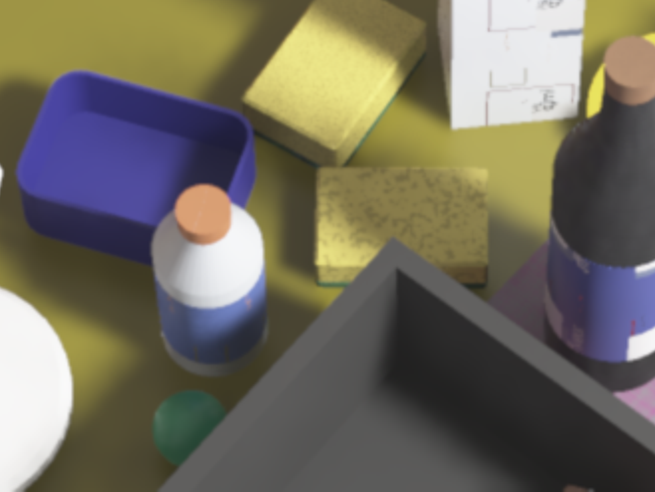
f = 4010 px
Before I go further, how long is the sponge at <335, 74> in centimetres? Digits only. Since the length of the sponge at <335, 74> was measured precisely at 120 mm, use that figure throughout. 12
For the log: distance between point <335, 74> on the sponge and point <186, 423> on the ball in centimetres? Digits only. 27
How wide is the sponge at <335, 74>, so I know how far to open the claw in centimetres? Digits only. 8
